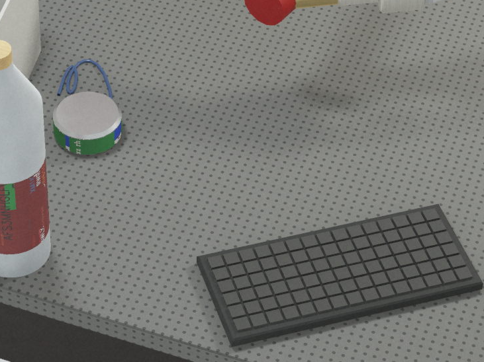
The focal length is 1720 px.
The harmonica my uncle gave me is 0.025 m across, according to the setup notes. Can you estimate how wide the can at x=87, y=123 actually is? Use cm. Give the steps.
Depth: about 210.1 cm
Opposite edges: (53, 123), (121, 123)
Apparent size = 121 - 53 = 68 px
Actual size = depth * apparent size / focal length = 210.1 * 68 / 1720 = 8.3 cm
